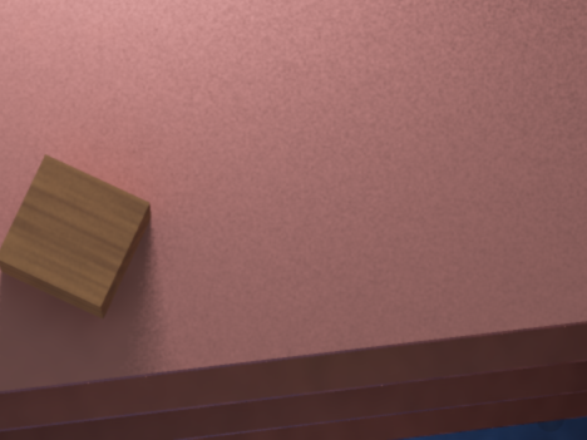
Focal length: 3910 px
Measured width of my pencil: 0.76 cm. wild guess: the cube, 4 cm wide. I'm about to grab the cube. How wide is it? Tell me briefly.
3.5 cm wide.
